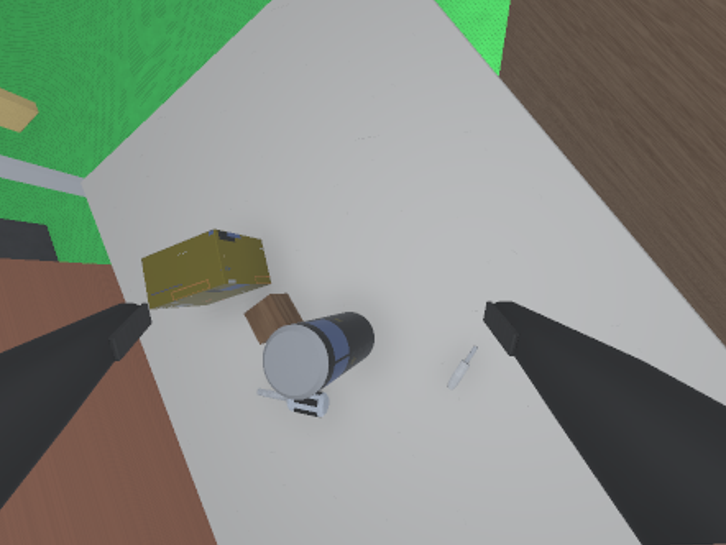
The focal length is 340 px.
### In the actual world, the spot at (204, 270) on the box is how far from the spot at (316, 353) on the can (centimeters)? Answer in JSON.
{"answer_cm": 16.4}

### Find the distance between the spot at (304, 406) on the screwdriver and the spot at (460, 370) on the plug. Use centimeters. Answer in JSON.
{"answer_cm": 16.1}

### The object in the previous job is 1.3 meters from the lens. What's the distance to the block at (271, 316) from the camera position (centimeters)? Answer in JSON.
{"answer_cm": 35.7}

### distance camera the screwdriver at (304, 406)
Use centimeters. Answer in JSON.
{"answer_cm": 35.8}

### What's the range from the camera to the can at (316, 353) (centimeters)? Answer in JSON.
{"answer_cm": 23.8}

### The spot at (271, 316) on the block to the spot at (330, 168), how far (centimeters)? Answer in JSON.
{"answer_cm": 17.7}

